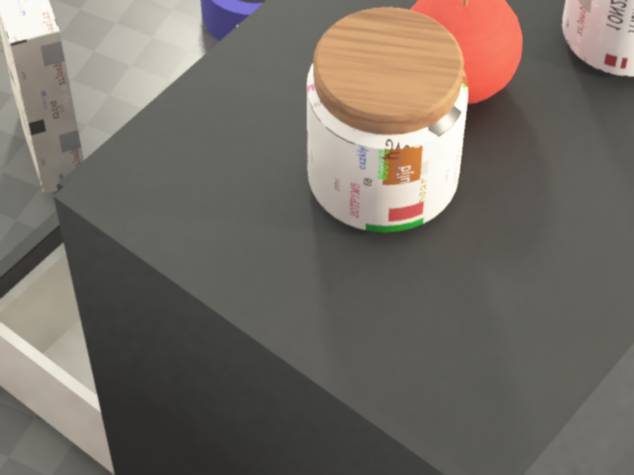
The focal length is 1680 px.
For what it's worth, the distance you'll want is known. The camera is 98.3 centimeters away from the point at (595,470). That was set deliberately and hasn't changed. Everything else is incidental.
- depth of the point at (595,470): 98.3 centimeters
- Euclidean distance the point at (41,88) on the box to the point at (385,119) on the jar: 53.6 centimeters
